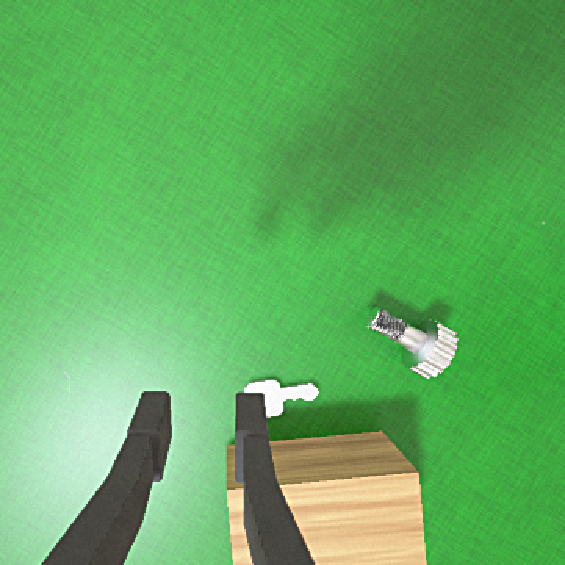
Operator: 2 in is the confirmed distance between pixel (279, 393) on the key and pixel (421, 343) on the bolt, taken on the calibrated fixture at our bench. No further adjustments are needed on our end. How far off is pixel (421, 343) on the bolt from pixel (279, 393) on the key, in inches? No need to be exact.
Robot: 2
